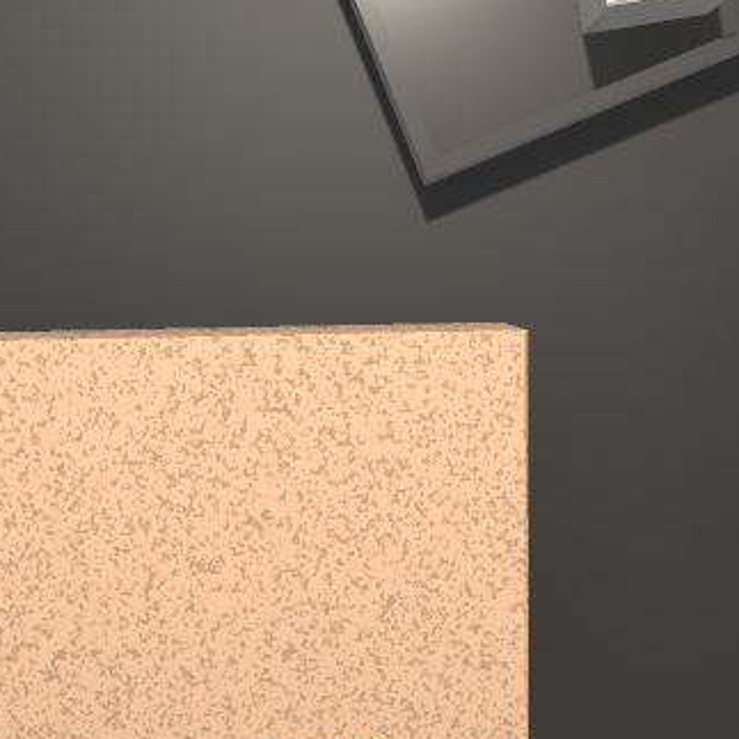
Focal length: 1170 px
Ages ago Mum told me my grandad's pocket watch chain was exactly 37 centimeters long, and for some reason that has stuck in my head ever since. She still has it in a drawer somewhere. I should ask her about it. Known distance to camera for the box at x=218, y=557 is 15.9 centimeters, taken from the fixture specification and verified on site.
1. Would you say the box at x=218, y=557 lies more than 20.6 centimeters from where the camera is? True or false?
false
